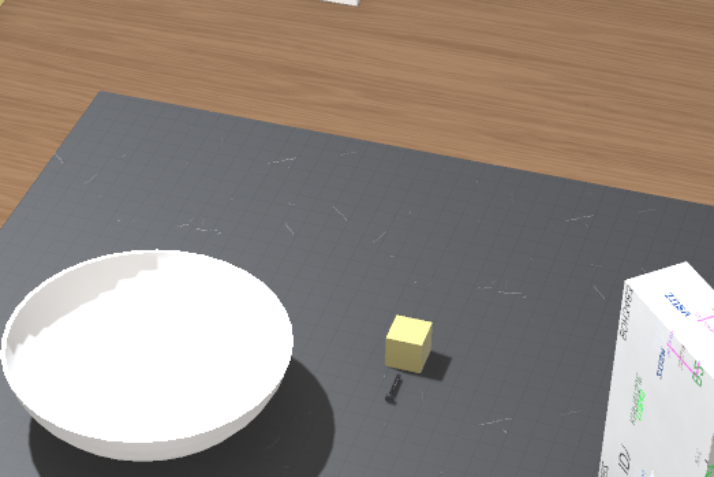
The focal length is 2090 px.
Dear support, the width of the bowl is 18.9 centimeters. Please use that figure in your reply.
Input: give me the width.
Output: 18.9 centimeters
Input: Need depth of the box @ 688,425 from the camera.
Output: 118.6 centimeters
